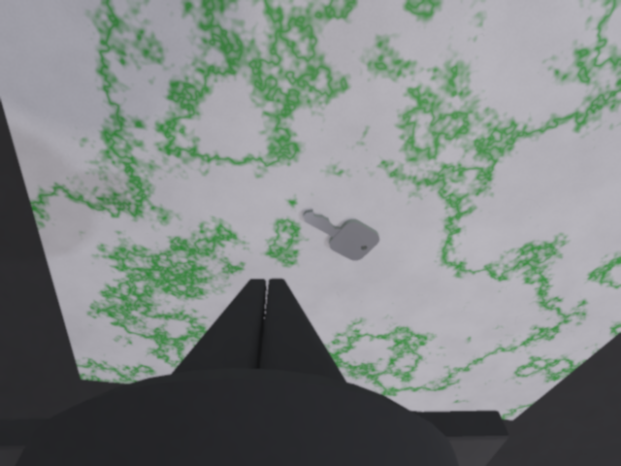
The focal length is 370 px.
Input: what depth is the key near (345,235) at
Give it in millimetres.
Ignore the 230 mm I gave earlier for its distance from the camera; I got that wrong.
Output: 226 mm
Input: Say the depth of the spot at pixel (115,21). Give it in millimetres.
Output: 156 mm
